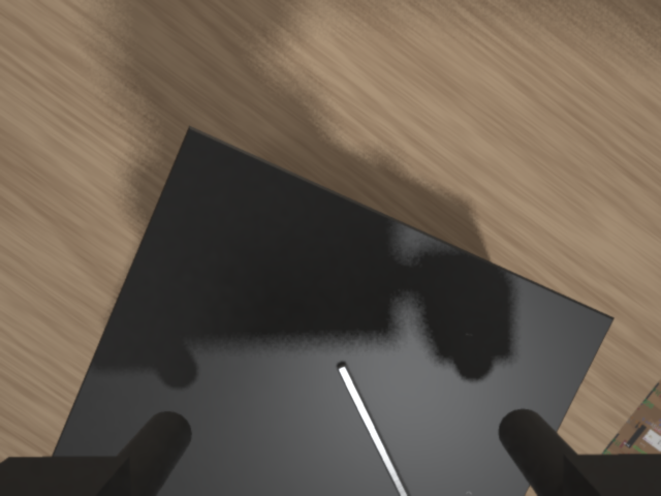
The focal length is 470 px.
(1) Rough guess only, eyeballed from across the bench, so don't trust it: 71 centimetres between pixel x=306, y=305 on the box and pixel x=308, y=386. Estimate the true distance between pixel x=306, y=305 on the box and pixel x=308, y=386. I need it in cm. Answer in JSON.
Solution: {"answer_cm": 2.4}
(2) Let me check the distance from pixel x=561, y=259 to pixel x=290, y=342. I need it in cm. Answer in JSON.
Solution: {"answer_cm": 15.9}
